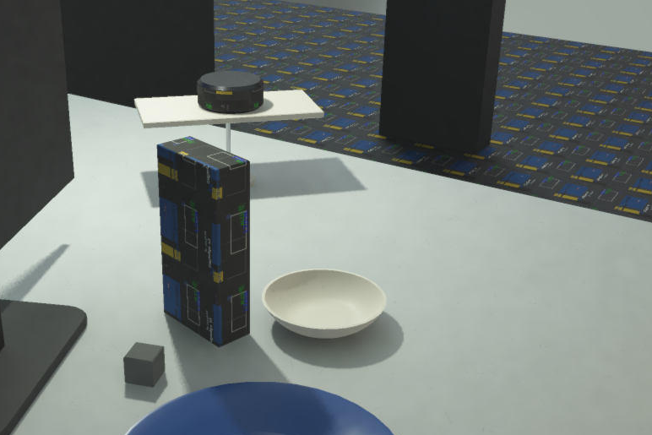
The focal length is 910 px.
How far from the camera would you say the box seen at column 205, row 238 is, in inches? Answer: 32.2 in
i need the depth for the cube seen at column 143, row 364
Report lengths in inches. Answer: 30.7 in
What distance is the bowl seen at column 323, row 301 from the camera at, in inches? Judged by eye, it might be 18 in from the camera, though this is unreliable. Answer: 36.6 in
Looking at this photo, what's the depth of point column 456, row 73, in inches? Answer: 122.5 in
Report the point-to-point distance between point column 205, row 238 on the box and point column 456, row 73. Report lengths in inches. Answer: 94.9 in
